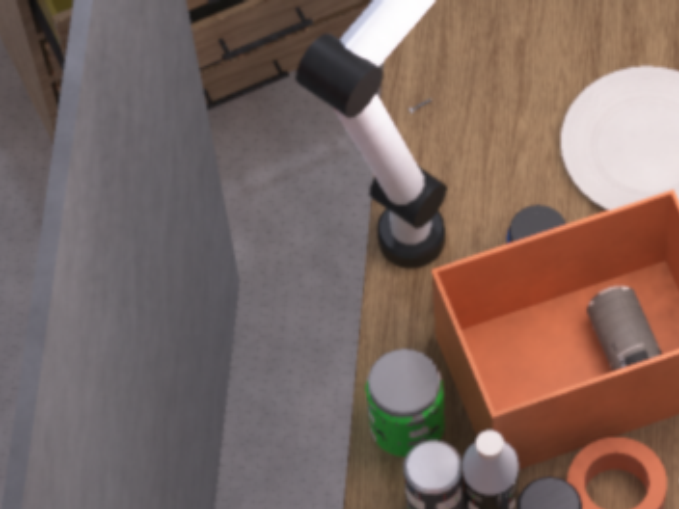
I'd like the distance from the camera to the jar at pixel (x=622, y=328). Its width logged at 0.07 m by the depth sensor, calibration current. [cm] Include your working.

Real span ≈ 7.0 cm (as stated)
Edge pixels: (599, 336), (645, 316)
Span in pixels = √((645 - 599)² + (336 - 316)²) = 50 px
Focal length ≈ 2930 px
Distance = focal length · real span / span in pixels = 2930 · 7.0 / 50 = 410.2 cm
